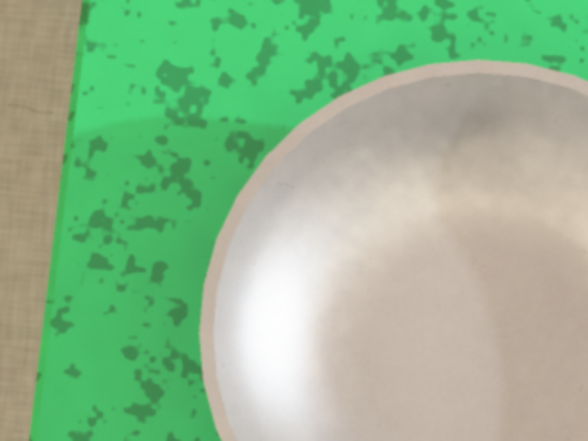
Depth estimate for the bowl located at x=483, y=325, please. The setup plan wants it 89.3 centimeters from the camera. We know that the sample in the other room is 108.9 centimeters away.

73 centimeters

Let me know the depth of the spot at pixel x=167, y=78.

74.9 centimeters

